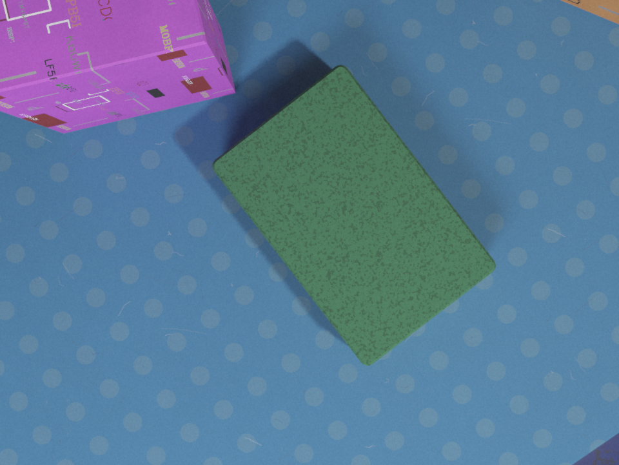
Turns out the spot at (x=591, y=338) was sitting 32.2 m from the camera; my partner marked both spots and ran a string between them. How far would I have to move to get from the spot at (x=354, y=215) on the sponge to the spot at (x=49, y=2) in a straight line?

13.6 cm

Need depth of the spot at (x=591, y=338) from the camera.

About 32.2 cm, going by the photo. Is 32.2 m a typo?

